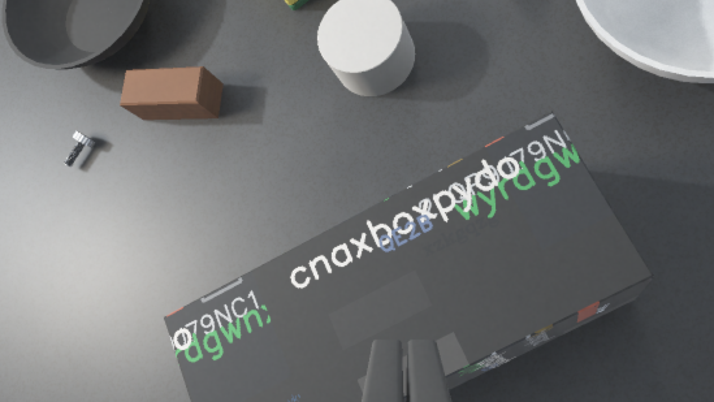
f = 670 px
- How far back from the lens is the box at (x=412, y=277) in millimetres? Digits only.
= 293
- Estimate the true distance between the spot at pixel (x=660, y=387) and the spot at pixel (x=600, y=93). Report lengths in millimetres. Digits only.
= 160
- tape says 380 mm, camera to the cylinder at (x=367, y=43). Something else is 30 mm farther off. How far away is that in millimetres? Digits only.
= 410
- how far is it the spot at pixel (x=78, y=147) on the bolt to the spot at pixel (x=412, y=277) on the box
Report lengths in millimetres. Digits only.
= 276
